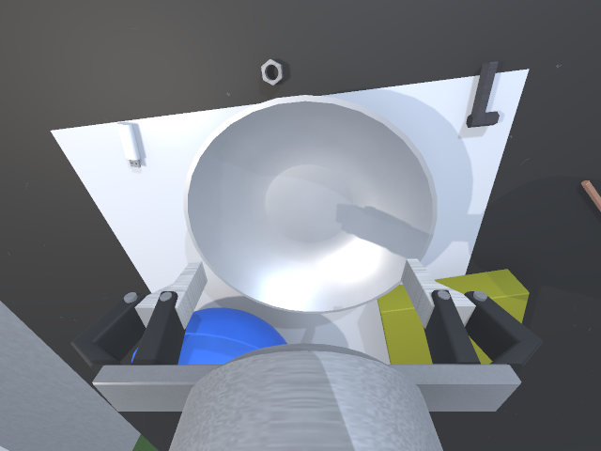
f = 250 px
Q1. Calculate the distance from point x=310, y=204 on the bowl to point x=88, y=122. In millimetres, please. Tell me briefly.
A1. Around 188 millimeters.

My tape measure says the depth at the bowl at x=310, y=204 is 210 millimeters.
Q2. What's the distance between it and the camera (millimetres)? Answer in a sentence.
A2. It's 210 millimeters, as stated.

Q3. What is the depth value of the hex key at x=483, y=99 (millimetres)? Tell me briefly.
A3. 156 millimeters.

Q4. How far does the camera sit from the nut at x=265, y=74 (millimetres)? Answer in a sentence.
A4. That's 159 millimeters.

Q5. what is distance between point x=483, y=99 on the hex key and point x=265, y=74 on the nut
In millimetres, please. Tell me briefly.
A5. 140 millimeters

